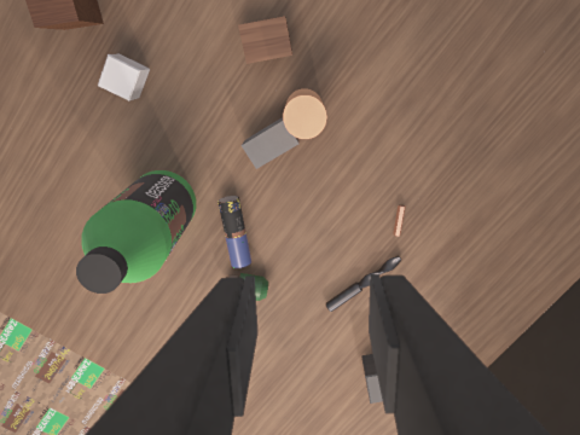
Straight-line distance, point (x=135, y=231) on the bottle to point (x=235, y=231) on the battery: 12.6 cm.
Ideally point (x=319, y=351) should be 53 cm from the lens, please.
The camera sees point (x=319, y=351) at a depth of 53.3 cm.
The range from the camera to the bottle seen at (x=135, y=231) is 35.2 cm.
